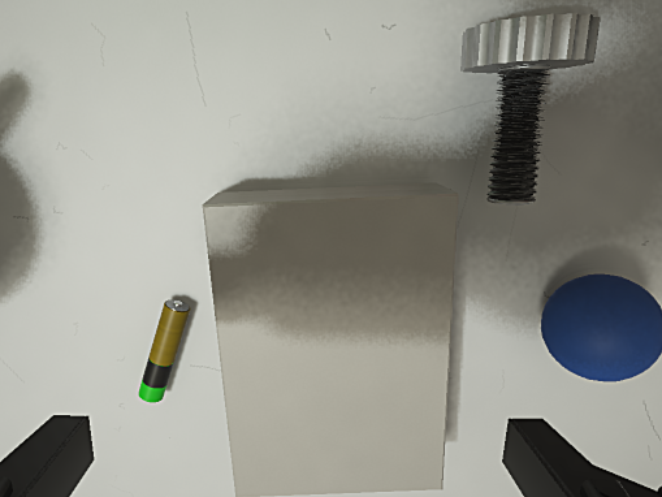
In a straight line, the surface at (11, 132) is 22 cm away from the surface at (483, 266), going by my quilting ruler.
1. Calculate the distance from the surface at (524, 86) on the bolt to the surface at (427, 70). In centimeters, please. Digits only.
4.2
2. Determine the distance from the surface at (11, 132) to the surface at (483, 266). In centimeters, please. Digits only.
22
